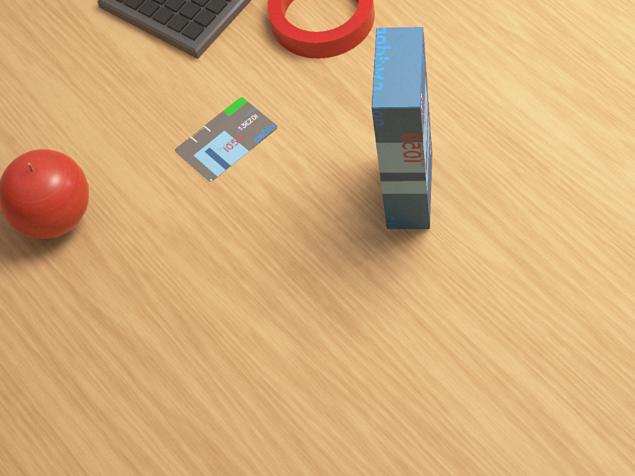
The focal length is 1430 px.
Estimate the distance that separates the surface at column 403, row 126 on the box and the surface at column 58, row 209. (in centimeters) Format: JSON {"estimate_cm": 32.5}
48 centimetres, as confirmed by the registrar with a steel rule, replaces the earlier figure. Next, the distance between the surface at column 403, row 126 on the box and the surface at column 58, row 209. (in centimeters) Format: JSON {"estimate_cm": 48}
